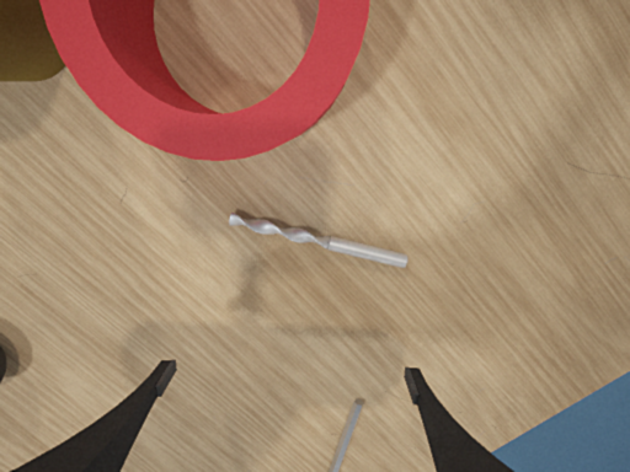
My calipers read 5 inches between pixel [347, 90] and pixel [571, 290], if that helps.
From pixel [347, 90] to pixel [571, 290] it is 5 inches.
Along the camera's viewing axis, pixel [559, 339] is 6 inches out.
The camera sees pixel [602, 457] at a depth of 38 inches.
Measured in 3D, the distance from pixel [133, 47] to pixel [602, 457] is 53 inches.
